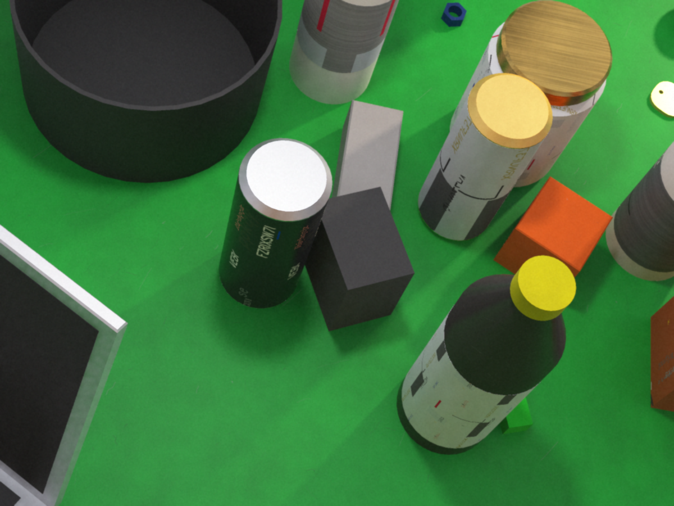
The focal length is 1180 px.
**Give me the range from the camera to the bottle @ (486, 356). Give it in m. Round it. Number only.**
0.62

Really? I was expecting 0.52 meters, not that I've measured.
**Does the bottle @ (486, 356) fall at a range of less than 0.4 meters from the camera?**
no

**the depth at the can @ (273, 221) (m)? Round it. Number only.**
0.65

